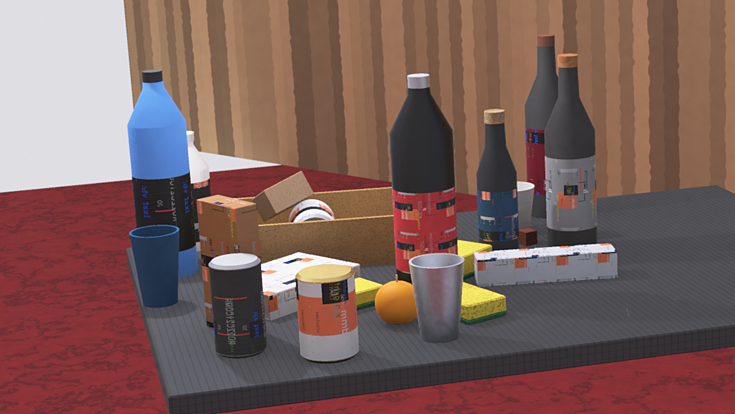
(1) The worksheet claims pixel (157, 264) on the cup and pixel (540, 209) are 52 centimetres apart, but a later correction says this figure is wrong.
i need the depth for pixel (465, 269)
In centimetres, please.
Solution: 224 centimeters.
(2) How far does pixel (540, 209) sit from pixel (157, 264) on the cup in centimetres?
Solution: 71 centimeters.
